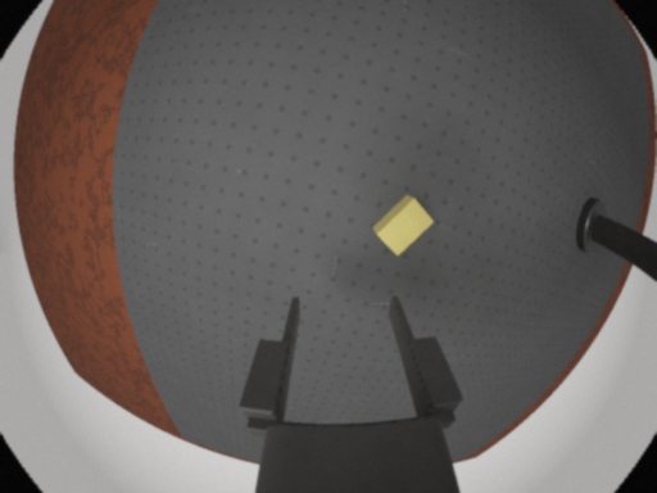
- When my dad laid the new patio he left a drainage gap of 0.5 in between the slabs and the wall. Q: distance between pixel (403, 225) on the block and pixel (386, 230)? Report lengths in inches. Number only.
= 0.6
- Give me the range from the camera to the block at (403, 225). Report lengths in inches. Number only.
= 7.7
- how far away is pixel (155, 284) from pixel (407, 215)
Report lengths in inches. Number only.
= 12.1
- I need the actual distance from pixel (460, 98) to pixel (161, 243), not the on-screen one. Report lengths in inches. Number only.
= 14
